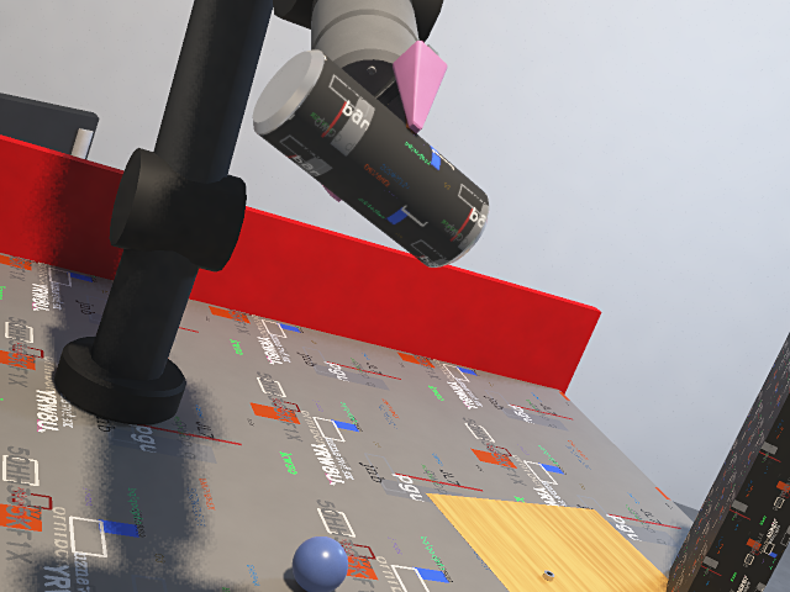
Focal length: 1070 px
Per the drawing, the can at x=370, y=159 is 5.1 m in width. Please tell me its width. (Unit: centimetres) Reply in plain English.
Roughly 5.1 cm. The 5.1 m figure must have the wrong number or unit.

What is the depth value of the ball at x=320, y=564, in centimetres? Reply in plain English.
Estimated at 79.4 cm.

